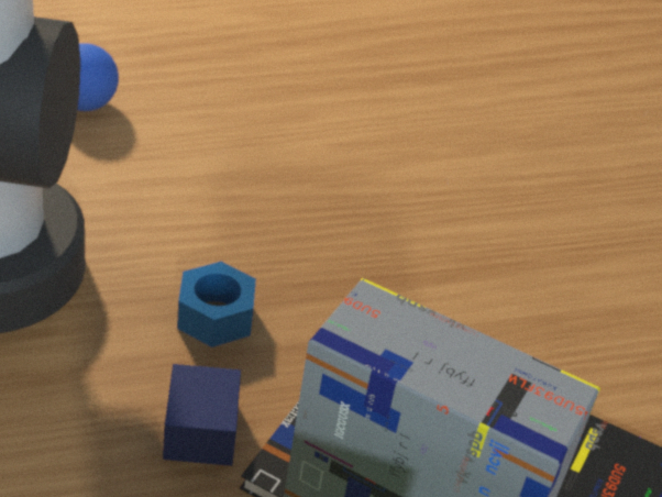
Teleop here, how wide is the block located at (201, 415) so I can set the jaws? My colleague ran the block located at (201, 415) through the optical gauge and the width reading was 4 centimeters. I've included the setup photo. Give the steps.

Real span ~ 4.0 cm (given)
There's nothing to calculate: the width is 4.0 cm.
